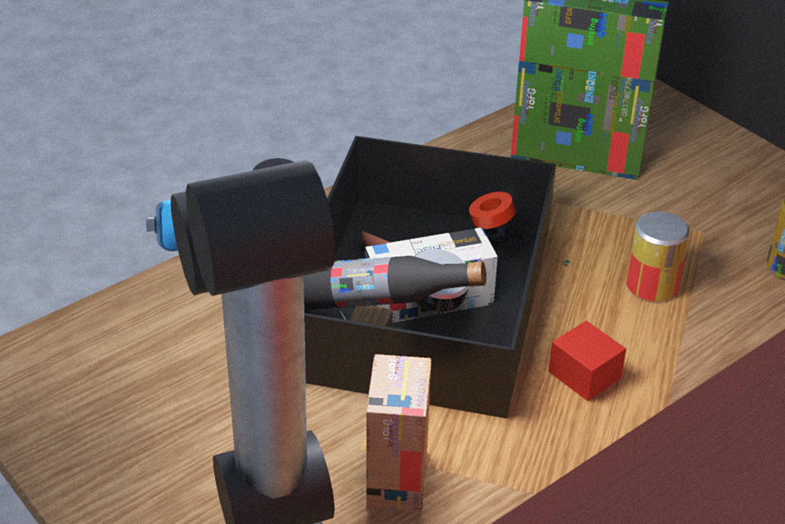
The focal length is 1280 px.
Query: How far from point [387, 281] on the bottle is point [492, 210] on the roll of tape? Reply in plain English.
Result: approx 0.25 meters
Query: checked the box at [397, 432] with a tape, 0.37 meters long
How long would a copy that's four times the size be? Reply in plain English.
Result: That comes to 1.48 meters.
